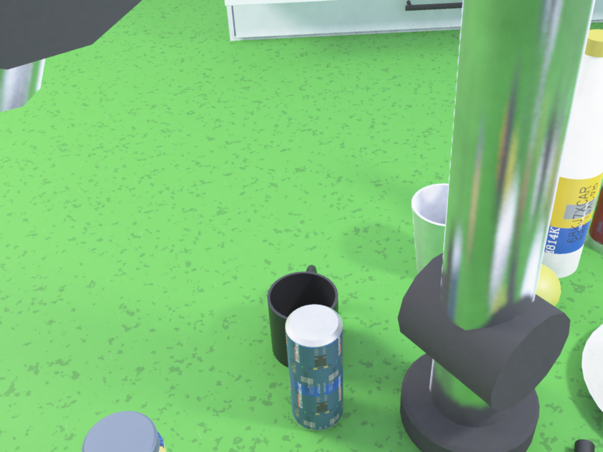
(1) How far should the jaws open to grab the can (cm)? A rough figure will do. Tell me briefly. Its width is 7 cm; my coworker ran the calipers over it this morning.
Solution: 7 cm wide.
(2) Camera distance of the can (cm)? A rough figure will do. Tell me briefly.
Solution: Depth: 87 cm.
